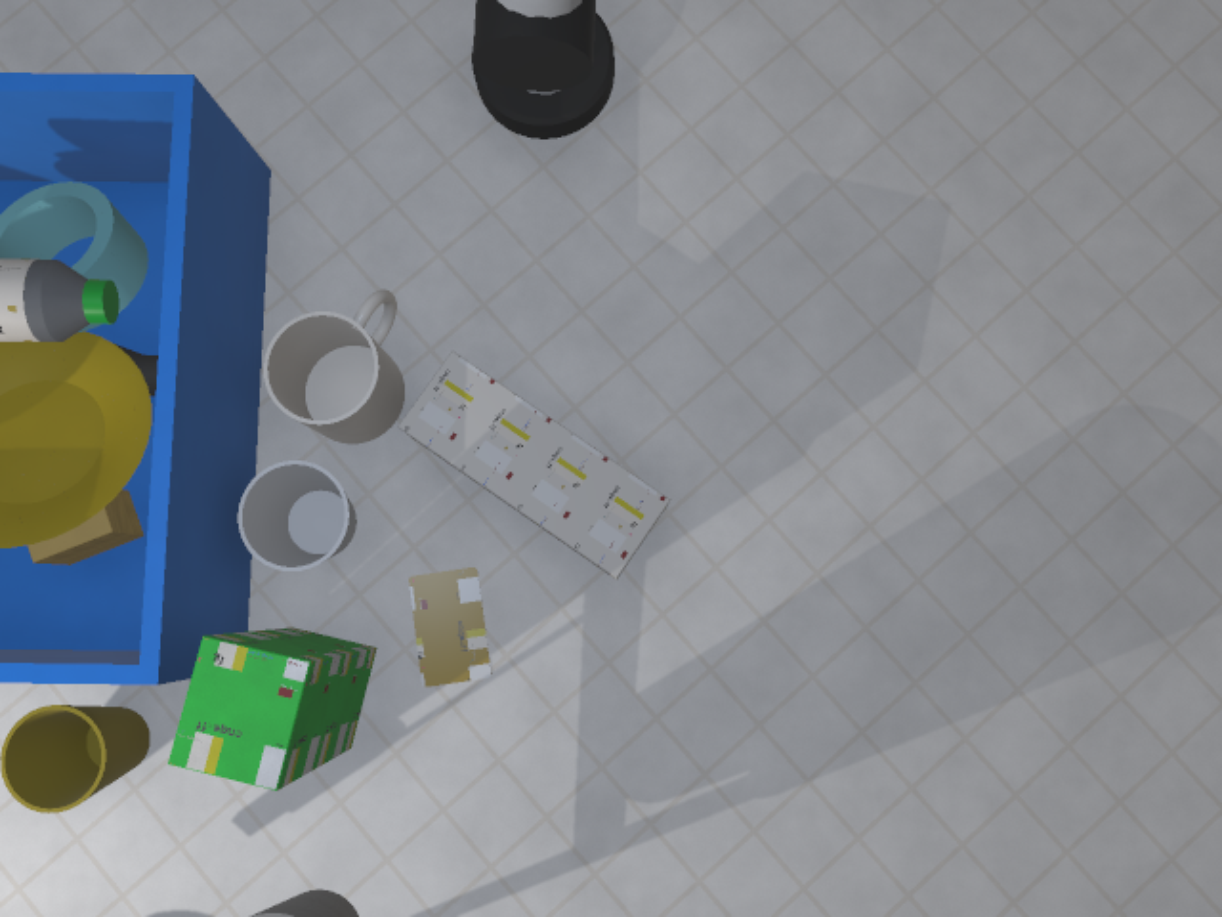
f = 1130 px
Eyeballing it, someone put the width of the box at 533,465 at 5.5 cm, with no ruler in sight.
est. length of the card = 8.5 cm.
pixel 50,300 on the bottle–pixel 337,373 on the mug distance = 22 cm.
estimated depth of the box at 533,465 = 82.1 cm.
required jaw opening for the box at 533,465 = 6.9 cm.
